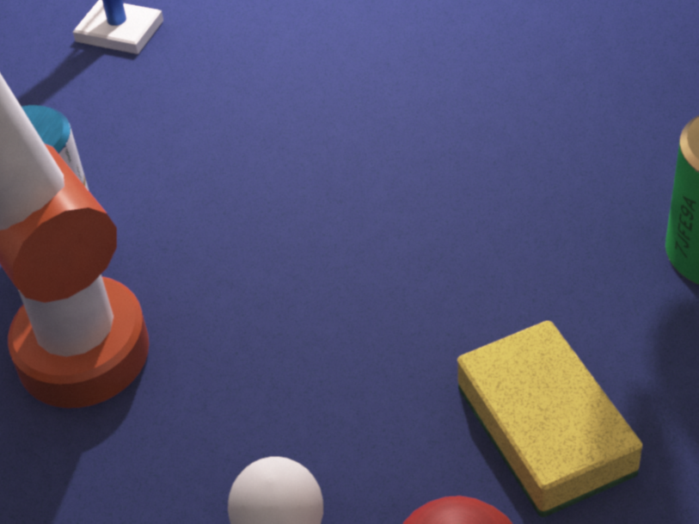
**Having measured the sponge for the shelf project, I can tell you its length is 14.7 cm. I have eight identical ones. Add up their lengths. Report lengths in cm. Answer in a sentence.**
That comes to 117.6 cm.

